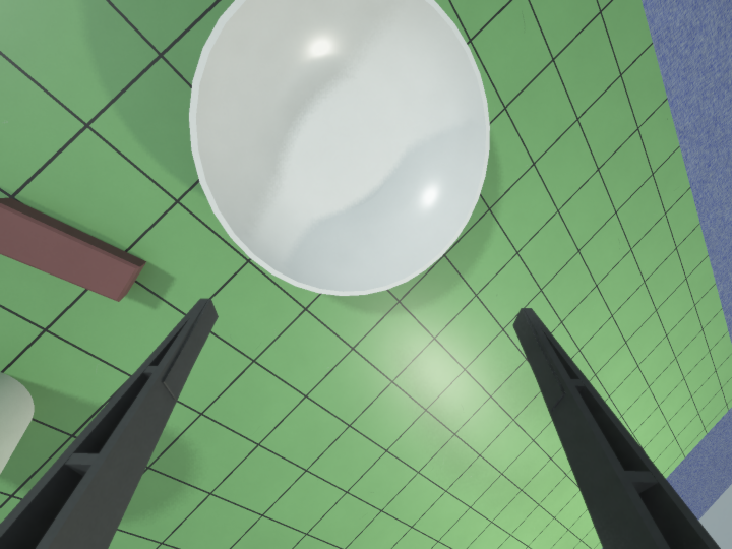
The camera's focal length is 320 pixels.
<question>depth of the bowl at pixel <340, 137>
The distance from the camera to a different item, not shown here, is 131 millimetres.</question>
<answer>It's 217 millimetres away.</answer>
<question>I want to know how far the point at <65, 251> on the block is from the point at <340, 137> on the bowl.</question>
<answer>Looks like 173 millimetres.</answer>
